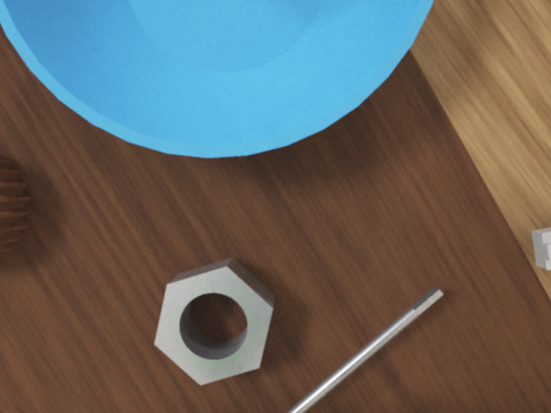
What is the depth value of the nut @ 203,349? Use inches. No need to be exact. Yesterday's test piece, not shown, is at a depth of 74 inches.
6
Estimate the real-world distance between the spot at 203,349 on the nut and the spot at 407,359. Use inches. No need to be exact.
3
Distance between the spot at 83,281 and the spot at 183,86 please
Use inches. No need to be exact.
3
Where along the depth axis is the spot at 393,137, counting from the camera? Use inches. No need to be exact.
6
